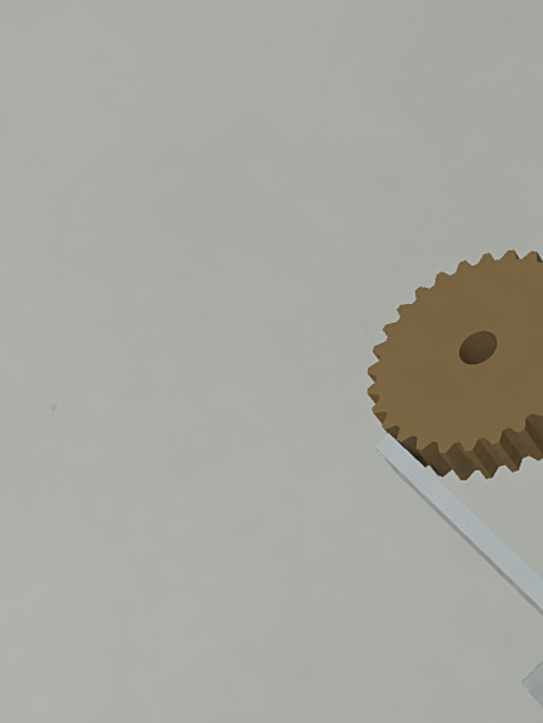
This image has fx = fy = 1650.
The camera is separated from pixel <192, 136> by 19.6 in.
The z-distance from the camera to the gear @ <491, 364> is 12 in.
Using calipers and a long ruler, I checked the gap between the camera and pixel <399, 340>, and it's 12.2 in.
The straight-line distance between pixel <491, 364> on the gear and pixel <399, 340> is 0.9 in.
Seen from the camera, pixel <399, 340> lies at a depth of 12.2 in.
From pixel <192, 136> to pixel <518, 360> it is 8.2 in.
